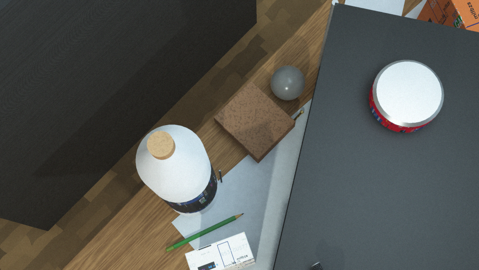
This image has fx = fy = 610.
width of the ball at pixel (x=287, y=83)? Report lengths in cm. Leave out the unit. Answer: 5.5
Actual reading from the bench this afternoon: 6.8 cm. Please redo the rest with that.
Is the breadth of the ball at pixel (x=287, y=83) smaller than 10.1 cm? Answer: yep
